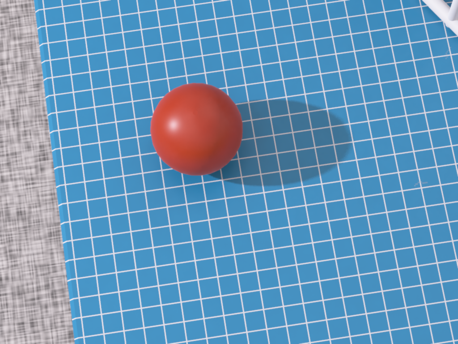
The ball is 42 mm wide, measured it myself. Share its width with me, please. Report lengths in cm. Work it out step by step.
True size = 4.2 cm (as stated)
No estimate is needed, so the answer is 4.2 cm.
